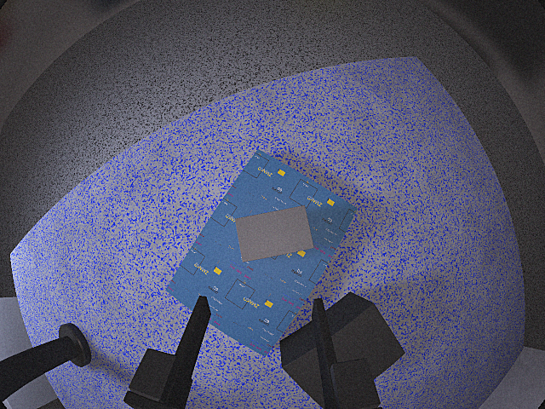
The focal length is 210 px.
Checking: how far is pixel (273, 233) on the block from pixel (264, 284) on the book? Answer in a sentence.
From pixel (273, 233) on the block to pixel (264, 284) on the book it is 67 mm.

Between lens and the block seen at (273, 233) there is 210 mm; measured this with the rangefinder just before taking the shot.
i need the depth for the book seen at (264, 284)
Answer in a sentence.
The camera sees the book seen at (264, 284) at a depth of 232 mm.

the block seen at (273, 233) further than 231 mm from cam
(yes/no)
No.

